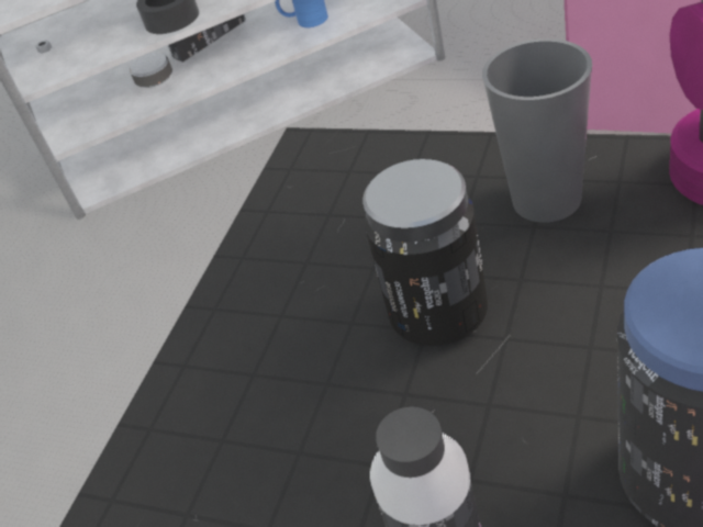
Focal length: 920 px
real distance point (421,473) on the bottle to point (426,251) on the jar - 145 millimeters
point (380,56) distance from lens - 2081 millimeters
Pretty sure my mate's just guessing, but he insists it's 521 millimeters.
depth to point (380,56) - 2081 millimeters
